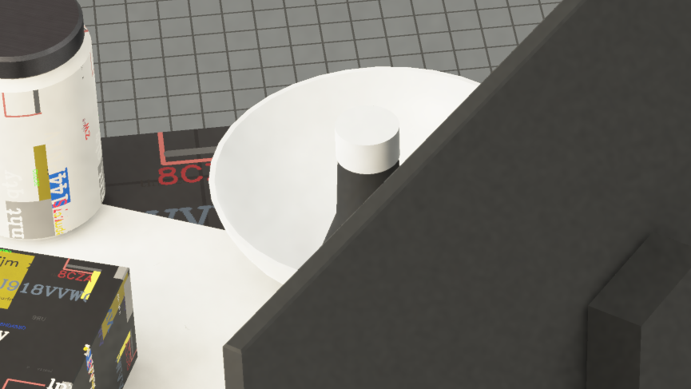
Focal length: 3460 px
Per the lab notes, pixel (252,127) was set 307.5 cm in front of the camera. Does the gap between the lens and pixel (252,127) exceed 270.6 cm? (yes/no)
Yes.
